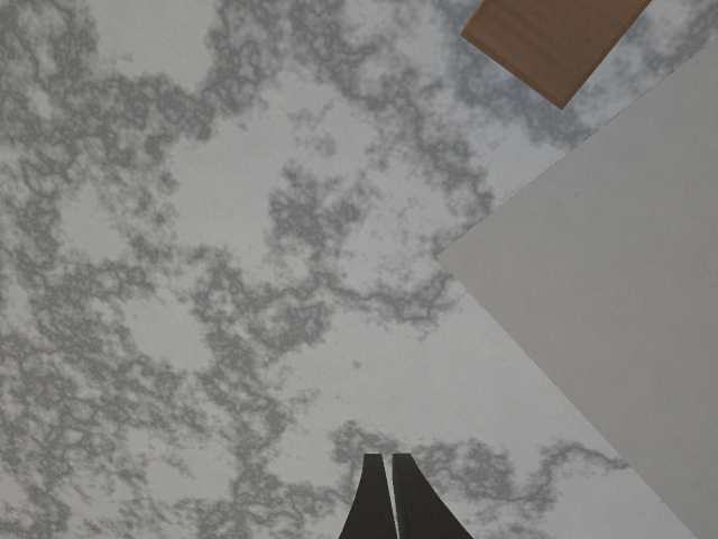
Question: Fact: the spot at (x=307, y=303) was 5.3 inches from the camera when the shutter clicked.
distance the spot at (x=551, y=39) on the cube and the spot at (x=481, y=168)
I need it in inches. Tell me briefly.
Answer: 1.3 inches

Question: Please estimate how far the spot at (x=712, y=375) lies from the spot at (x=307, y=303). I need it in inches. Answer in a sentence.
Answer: It comes to 3.5 inches.

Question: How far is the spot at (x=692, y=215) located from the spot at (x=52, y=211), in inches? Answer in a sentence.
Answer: It comes to 5.4 inches.

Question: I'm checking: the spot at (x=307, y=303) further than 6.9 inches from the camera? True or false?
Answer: False.

